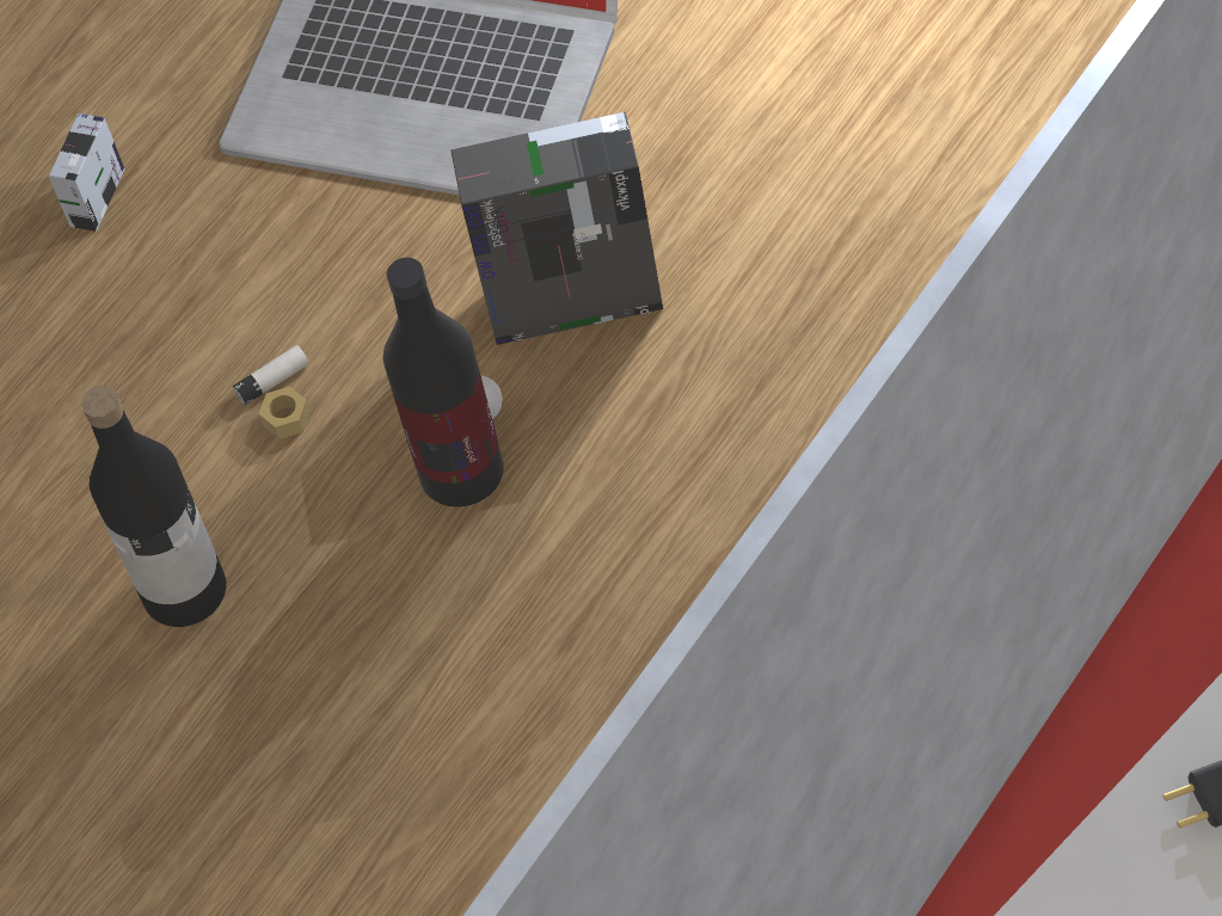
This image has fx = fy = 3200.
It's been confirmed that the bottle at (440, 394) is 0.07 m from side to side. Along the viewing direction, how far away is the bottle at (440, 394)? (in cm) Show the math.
Physical size = 7.0 cm (as stated)
Edges: (394, 393), (478, 370)
Size in the image = √((478 − 394)² + (393 − 370)²) = 87 px
Depth = focal length × physical size / size in the image = 3200 × 7.0 / 87 = 257.5 cm
